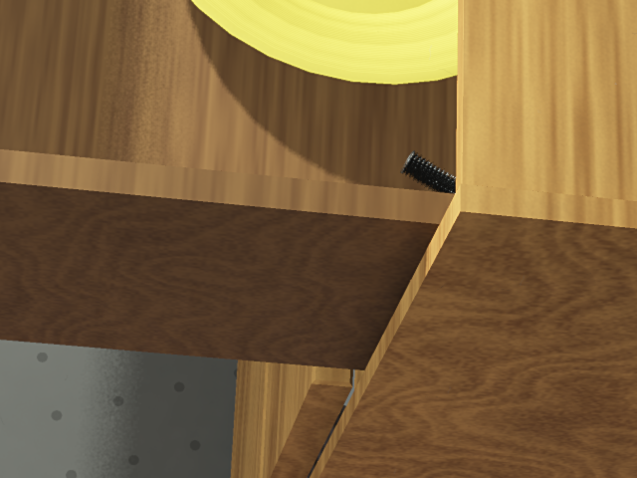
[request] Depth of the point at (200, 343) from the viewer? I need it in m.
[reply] 0.492 m
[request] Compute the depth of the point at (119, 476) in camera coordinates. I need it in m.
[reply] 0.772 m
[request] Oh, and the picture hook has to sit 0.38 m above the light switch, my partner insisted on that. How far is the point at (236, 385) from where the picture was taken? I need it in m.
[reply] 0.785 m
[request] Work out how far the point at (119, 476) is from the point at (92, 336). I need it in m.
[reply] 0.292 m
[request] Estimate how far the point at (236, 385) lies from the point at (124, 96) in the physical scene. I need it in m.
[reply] 0.28 m
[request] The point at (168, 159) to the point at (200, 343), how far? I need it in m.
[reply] 0.06 m
